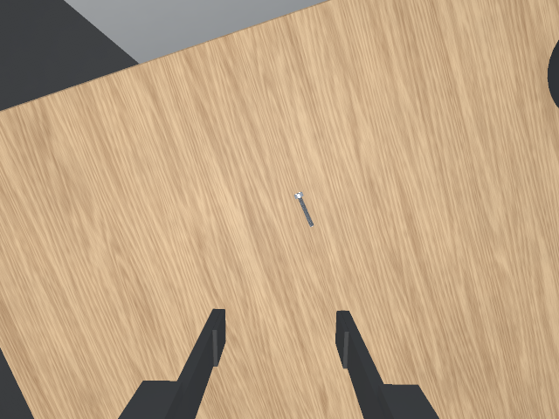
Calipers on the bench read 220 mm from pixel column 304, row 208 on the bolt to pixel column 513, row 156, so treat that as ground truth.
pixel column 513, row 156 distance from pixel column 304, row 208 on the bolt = 220 mm
